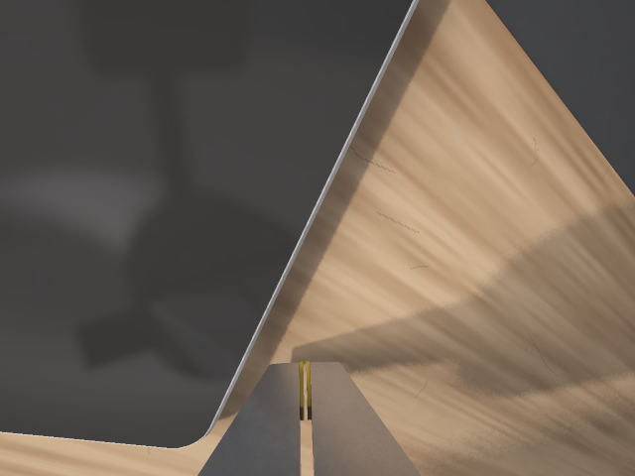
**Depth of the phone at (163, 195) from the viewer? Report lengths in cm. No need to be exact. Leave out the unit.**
9

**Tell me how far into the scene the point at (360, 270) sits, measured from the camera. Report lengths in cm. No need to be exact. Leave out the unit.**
12

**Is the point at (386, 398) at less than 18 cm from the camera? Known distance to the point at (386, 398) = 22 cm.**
no

